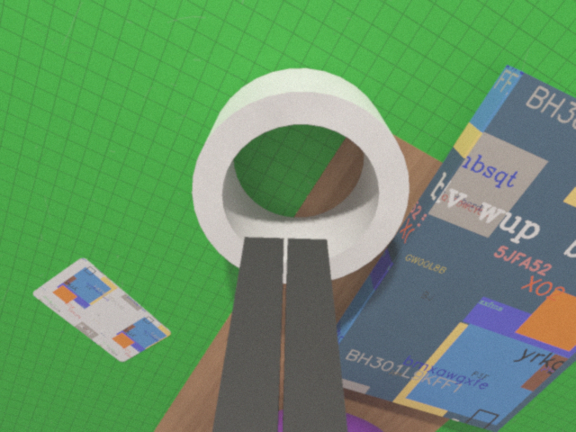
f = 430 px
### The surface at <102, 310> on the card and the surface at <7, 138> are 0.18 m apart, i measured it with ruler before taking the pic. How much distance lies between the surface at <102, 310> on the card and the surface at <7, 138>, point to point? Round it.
0.18 m.

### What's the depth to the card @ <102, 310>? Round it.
~0.42 m.

